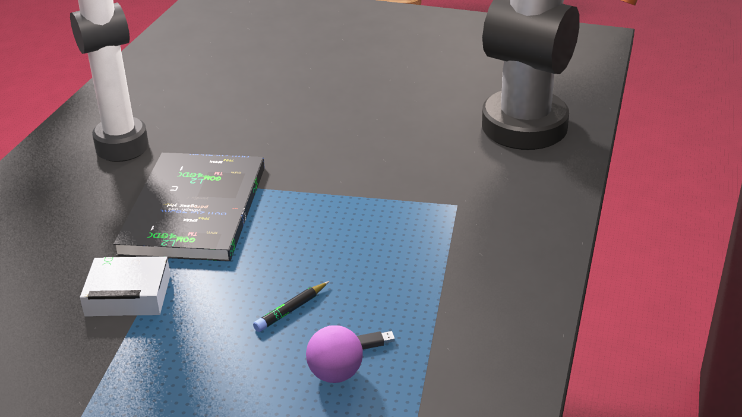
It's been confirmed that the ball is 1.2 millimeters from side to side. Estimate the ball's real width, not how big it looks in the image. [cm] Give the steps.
1.2 millimeters can't be right, so I'll go by the picture.
Distance from the camera ≈ 99.9 cm
Edges: (309, 341), (359, 366)
Apparent size = √((359 − 309)² + (366 − 341)²) = 56 px
Focal length ≈ 1010 px
Actual size = distance from the camera × apparent size / focal length = 99.9 × 56 / 1010 = 5.5 cm
